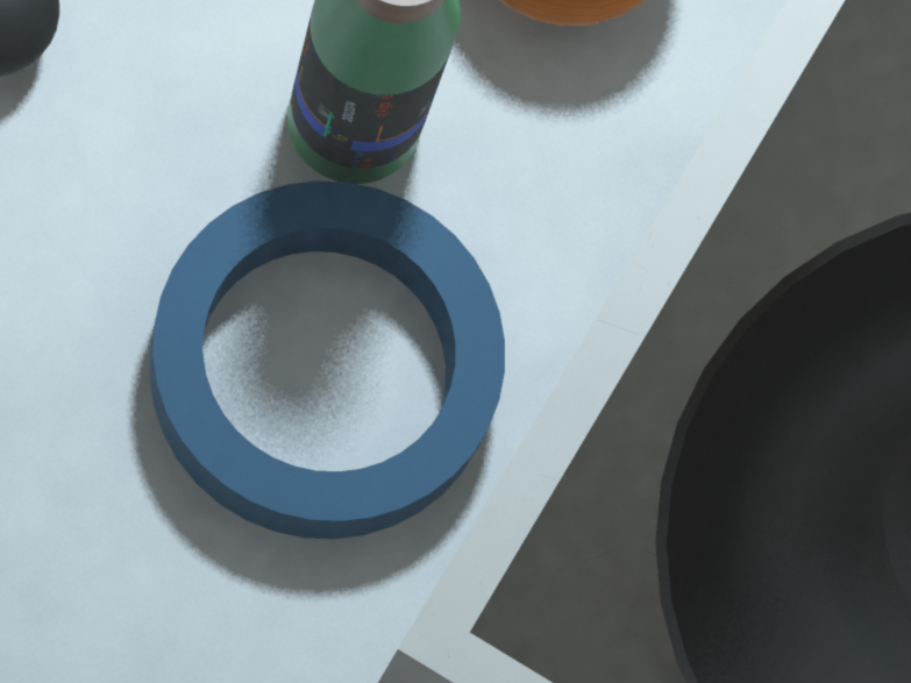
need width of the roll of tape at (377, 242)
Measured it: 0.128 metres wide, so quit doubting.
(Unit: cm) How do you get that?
Physical size ≈ 12.8 cm (your figure)
No estimate is needed, so the answer is 12.8 cm.
